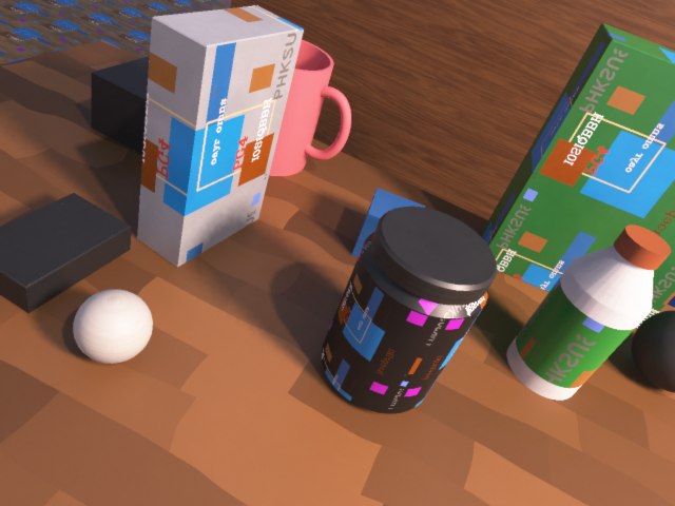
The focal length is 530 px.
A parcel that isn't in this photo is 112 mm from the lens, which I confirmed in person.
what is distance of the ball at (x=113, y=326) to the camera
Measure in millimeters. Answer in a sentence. The range from the camera to the ball at (x=113, y=326) is 290 mm.
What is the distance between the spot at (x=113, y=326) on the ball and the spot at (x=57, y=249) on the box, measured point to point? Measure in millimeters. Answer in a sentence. As the crow flies, the spot at (x=113, y=326) on the ball to the spot at (x=57, y=249) on the box is 87 mm.
